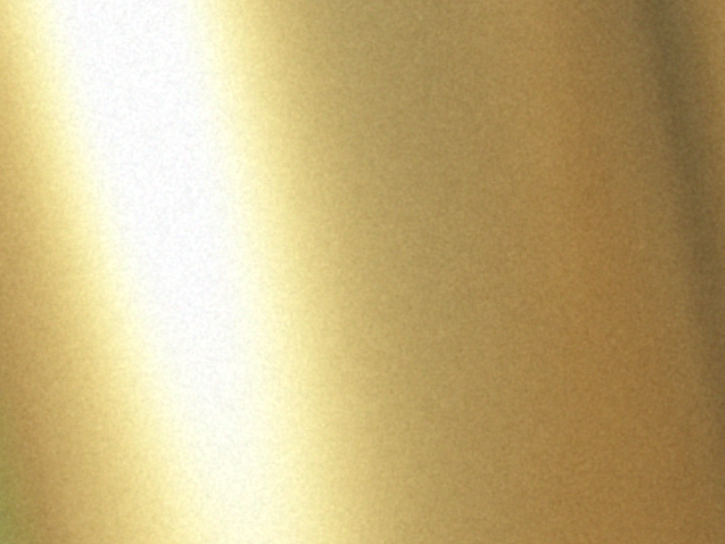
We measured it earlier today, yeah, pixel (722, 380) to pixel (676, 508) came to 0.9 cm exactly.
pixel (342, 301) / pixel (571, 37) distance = 2.1 cm.
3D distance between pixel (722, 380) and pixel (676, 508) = 0.9 cm.
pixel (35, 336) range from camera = 12.1 cm.
